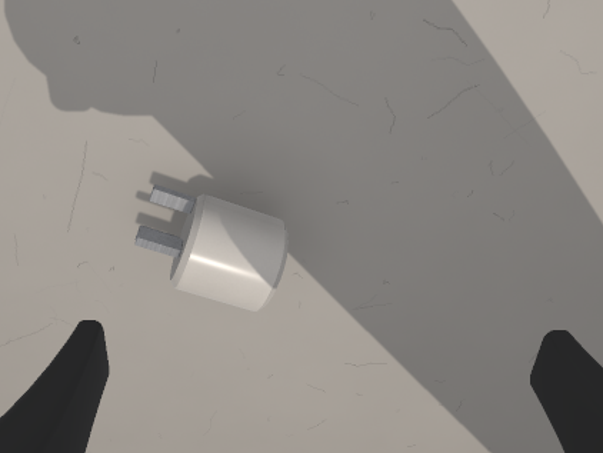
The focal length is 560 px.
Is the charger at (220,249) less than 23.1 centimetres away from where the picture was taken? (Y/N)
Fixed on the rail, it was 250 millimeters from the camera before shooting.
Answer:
N.
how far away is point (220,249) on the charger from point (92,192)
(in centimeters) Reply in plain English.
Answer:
Straight line: 8 centimetres.
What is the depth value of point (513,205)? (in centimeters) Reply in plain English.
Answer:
Depth: 30.2 centimetres.
